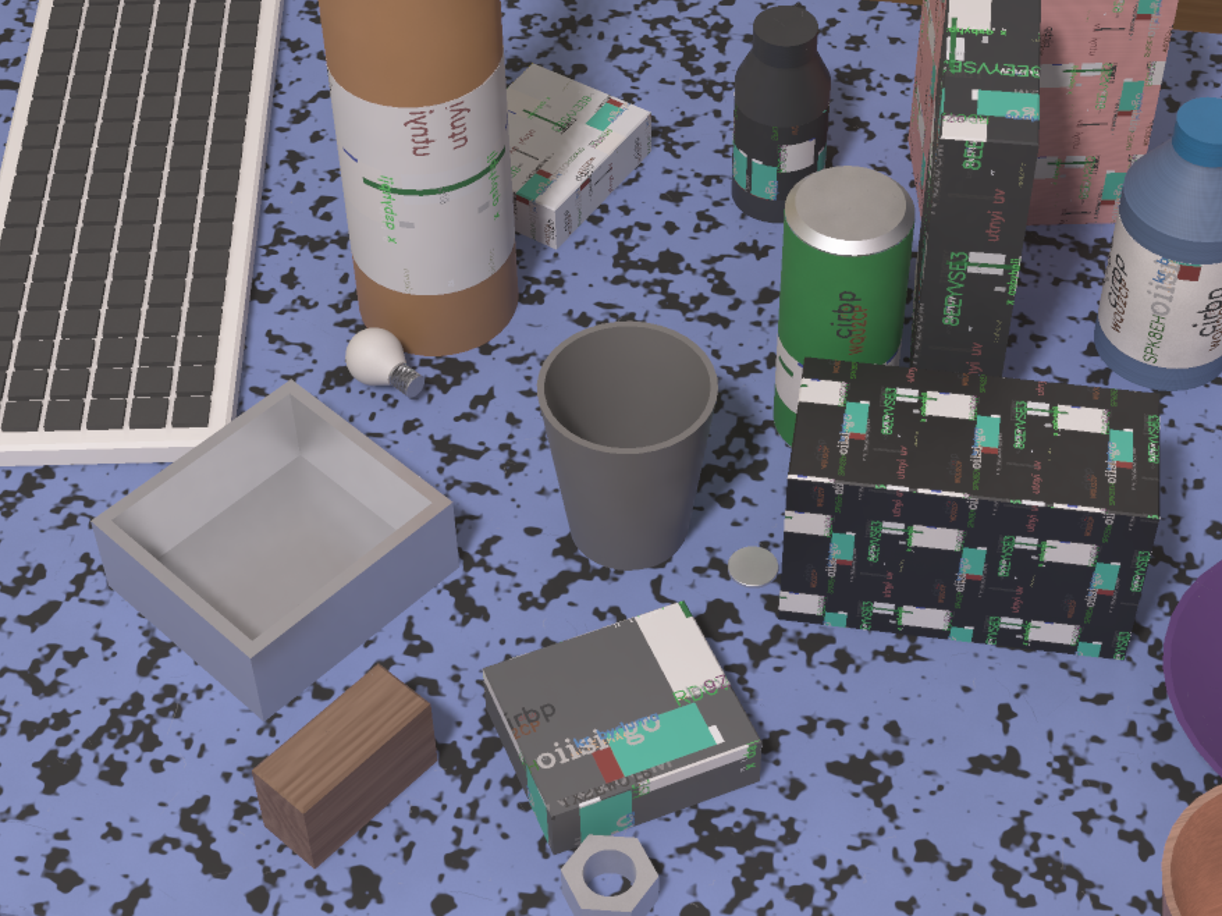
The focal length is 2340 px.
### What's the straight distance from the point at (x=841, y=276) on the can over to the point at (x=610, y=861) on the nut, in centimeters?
25.1 cm

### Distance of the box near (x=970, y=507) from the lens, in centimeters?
90.4 cm

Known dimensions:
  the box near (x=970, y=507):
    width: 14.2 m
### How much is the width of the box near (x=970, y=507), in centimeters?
14.2 m can't be right. It looks like about 14.2 cm.

